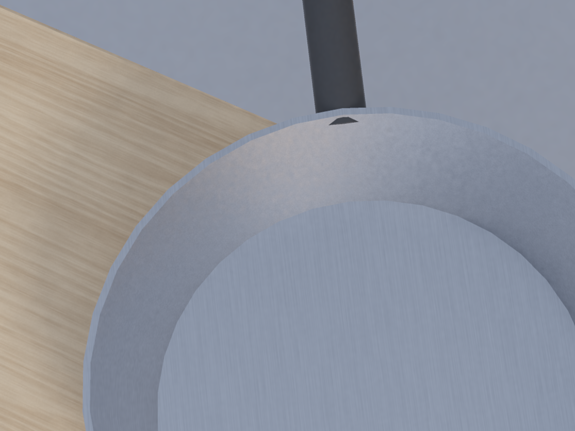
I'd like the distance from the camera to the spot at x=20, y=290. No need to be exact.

Roughly 0.86 metres.

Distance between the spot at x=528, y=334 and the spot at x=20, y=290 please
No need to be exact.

Roughly 0.22 metres.

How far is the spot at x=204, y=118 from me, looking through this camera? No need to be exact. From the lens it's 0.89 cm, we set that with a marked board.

0.89 cm can't be right. It looks like about 0.89 metres.

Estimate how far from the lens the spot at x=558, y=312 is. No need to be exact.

Roughly 0.85 metres.

